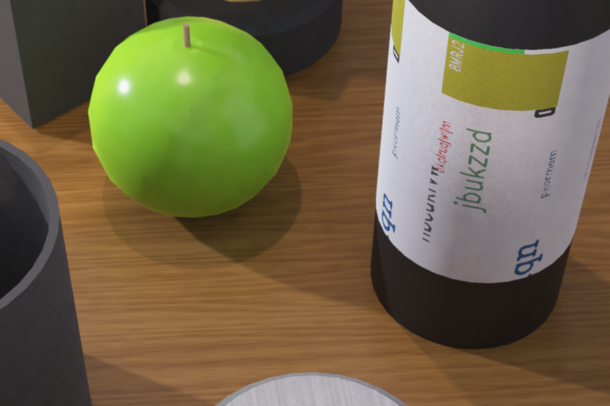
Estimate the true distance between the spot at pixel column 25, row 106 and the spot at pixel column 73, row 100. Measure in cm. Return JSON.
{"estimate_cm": 2.3}
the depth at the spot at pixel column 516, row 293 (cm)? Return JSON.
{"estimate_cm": 49.2}
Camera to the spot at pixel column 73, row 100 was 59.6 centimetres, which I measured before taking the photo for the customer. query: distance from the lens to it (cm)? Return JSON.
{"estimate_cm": 59.6}
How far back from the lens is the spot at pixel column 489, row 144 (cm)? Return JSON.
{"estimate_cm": 43.4}
